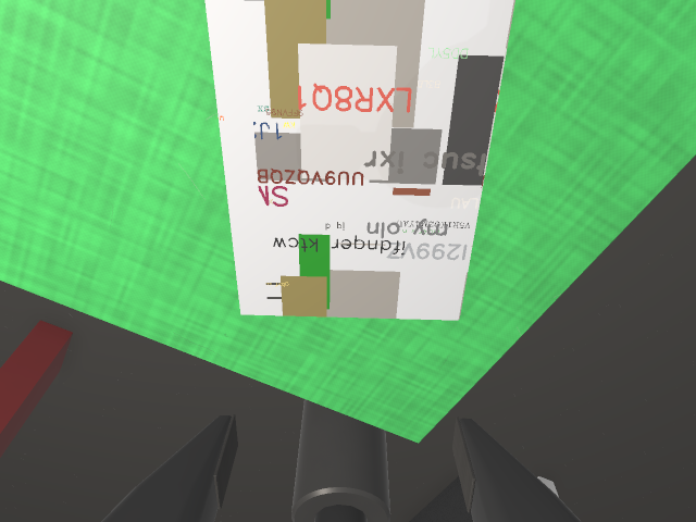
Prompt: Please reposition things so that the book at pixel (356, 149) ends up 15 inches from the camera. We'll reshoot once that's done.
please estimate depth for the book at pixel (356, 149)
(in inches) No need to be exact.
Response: Somewhere near 11 inches.

